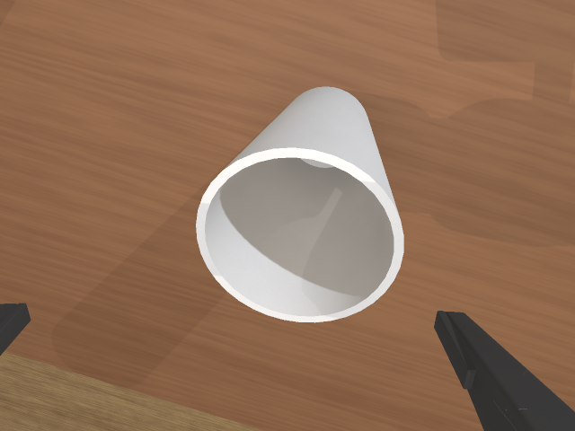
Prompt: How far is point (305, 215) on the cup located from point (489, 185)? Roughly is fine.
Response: 0.11 meters

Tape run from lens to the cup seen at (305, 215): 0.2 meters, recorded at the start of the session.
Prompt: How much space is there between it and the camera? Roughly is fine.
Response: 0.2 meters

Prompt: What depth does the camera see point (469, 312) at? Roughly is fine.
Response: 0.28 meters

